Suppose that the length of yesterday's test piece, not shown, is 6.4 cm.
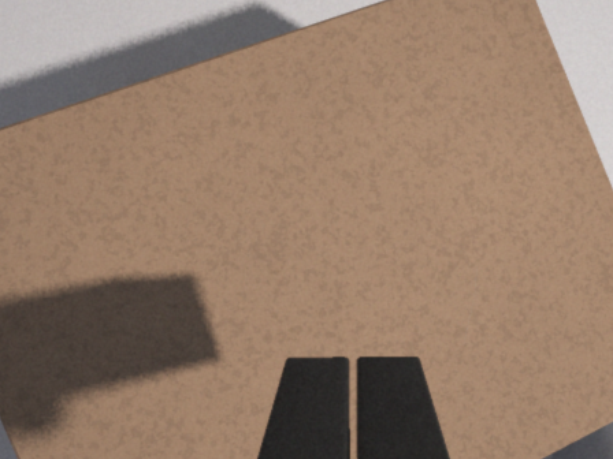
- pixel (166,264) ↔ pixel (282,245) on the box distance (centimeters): 2.4
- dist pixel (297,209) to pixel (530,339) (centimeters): 6.1
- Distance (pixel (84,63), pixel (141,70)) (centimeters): 2
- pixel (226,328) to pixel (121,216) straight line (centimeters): 3.1
